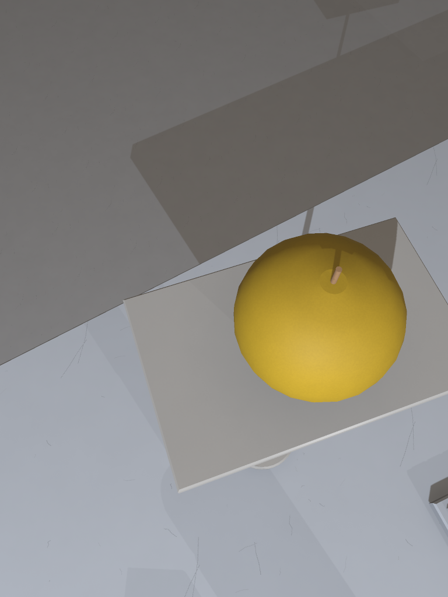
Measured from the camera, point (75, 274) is 143.3 centimetres away.
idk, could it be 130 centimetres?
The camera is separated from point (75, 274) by 143.3 centimetres.
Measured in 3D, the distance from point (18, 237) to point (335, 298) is 147.4 centimetres.
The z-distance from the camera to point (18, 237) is 148.8 centimetres.
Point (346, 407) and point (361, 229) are 11 centimetres apart.
